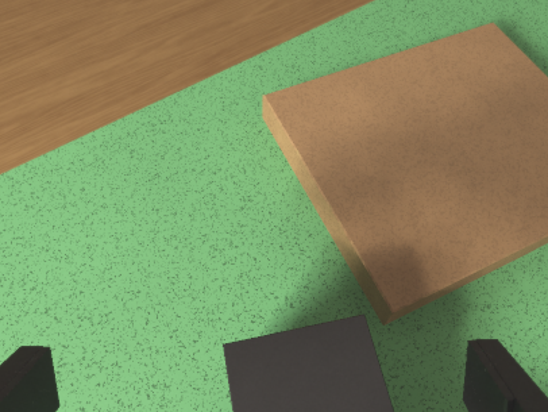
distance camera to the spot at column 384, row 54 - 12.2 inches
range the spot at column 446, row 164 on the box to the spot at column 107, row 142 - 7.1 inches
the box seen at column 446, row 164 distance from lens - 9.5 inches
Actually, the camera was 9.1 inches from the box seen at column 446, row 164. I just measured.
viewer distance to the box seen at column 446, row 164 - 9.1 inches
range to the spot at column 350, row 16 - 12.3 inches
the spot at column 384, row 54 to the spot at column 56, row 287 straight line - 8.8 inches
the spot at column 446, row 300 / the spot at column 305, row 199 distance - 3.2 inches
